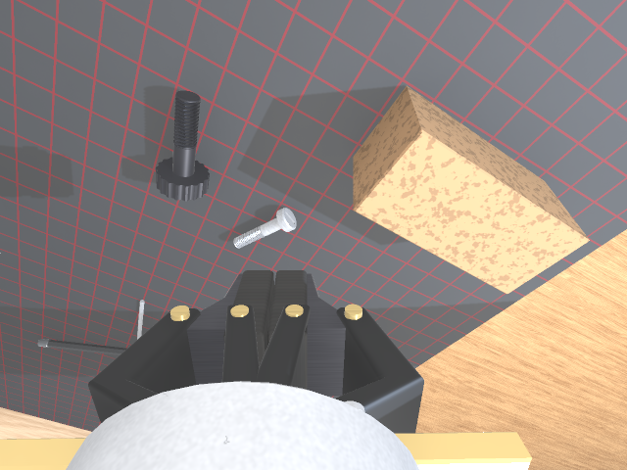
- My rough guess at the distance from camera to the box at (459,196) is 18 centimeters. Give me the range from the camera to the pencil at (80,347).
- approx. 35.9 centimeters
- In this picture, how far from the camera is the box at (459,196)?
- approx. 15.5 centimeters
